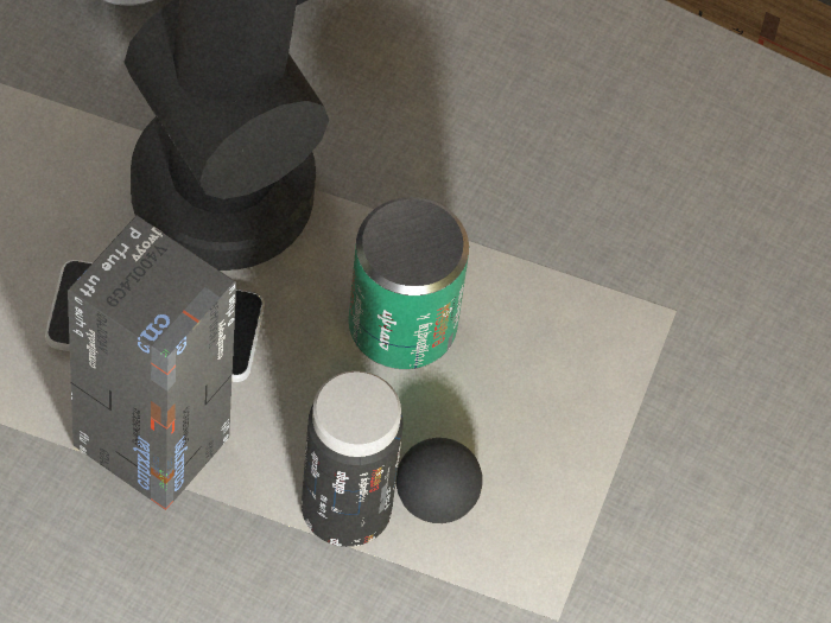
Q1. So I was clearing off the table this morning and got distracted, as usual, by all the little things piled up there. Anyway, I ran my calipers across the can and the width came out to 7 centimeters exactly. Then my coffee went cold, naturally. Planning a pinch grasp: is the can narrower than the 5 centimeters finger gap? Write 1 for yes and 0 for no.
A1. 0

